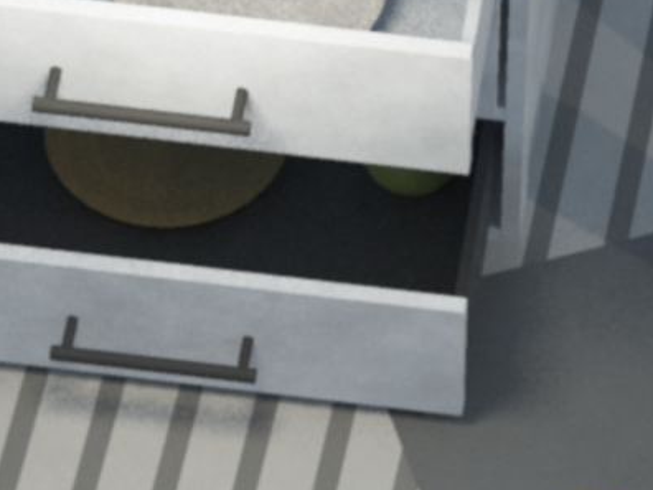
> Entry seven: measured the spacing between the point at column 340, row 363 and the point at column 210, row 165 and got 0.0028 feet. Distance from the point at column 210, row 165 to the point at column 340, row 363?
About 0.7 feet, going by the photo. Is 0.0028 feet a typo?
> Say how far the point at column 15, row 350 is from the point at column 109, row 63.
1.1 feet.
